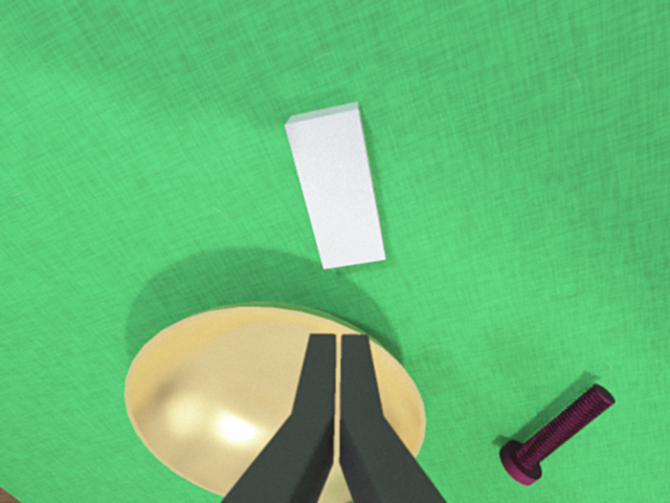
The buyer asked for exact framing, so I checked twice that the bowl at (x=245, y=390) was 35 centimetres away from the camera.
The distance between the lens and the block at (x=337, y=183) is 23.2 centimetres.
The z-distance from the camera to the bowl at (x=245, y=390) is 35 centimetres.
